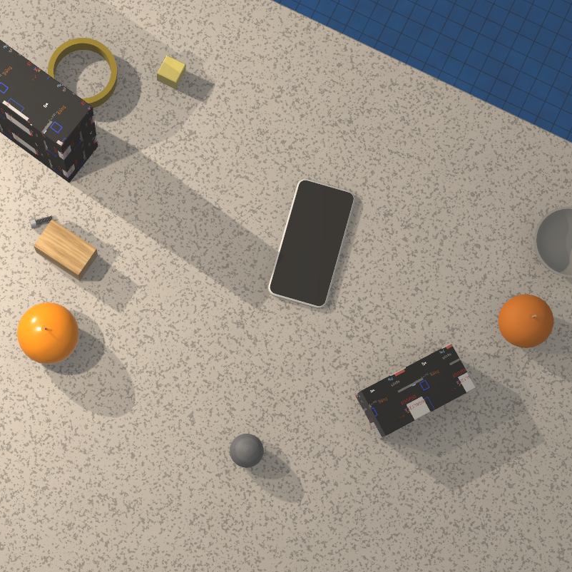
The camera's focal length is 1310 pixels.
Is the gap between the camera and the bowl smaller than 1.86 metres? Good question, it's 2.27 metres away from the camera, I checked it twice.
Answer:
no
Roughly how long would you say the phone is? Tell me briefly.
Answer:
0.21 metres end to end.
